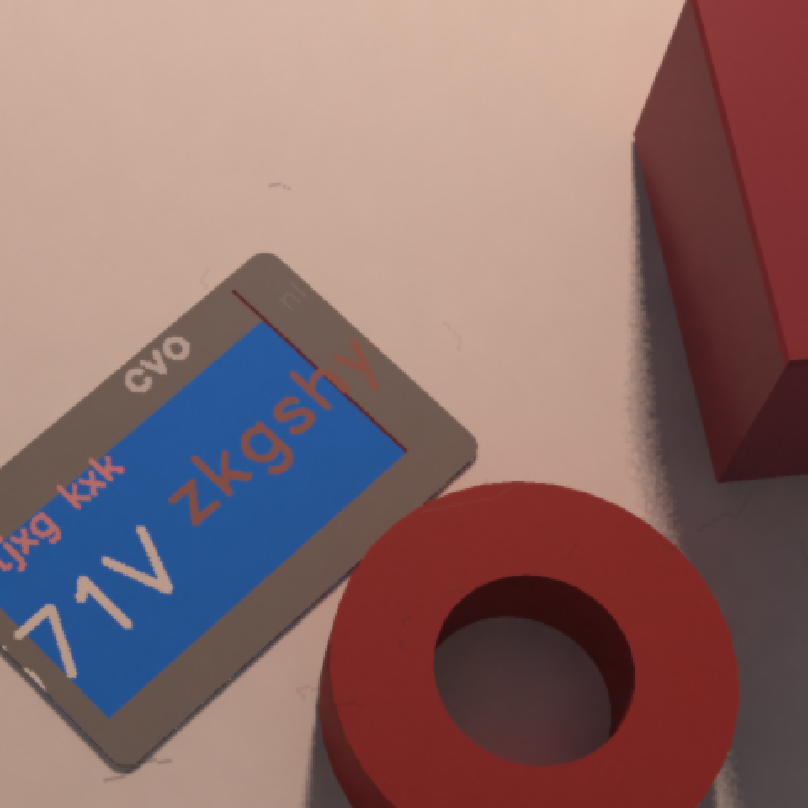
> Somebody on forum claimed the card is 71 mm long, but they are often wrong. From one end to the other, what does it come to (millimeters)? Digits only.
86
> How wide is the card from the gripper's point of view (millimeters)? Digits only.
54
